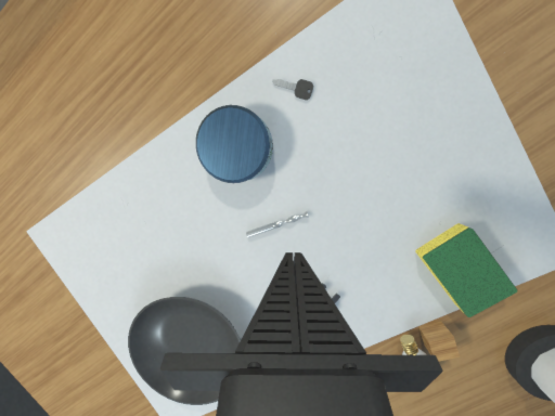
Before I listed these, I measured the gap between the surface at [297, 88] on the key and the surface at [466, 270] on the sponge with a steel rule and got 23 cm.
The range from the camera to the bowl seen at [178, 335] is 30.2 cm.
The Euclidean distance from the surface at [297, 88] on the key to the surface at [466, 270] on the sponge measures 23 cm.
